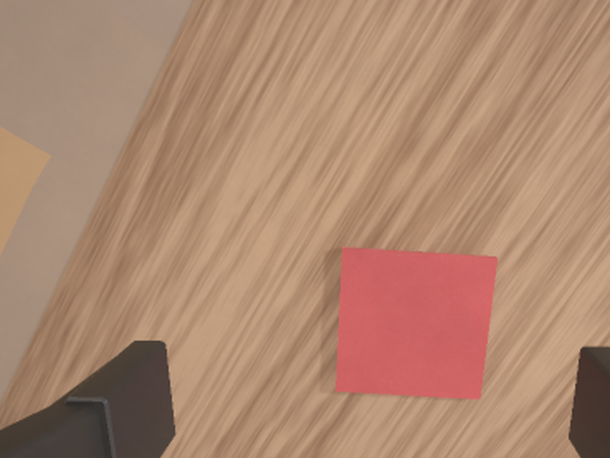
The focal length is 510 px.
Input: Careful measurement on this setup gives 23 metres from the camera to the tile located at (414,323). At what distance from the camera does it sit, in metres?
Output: Roughly 0.2 metres. The 23 metres figure must have the wrong number or unit.
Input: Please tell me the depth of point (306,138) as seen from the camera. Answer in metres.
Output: That's 0.199 metres.
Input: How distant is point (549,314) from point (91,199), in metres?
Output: Estimated: 0.187 metres.
